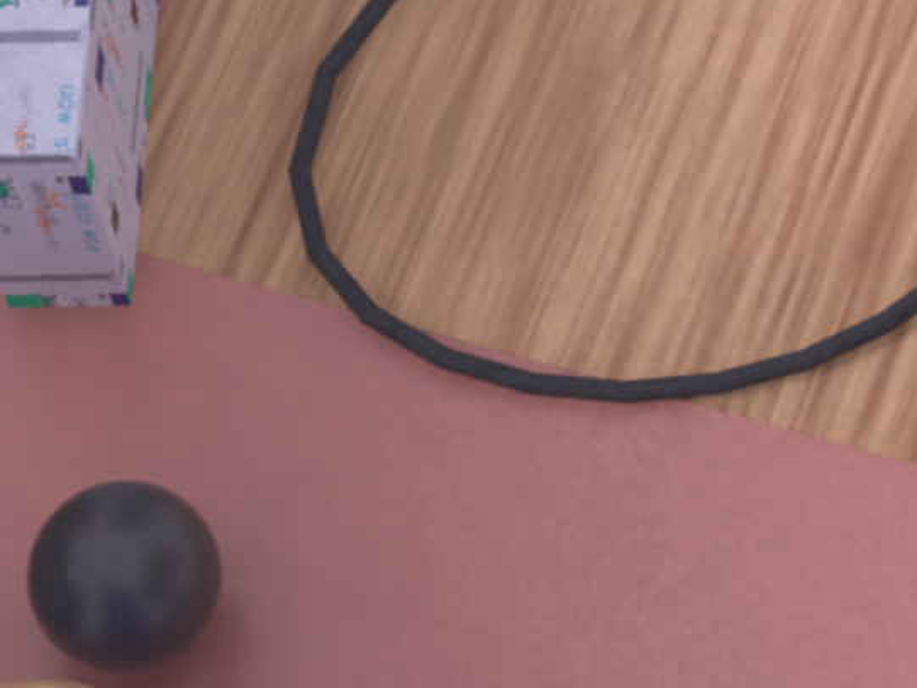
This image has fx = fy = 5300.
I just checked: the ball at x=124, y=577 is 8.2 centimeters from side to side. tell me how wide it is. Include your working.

Physical size = 8.2 cm (from the question)
Answer: 8.2 cm
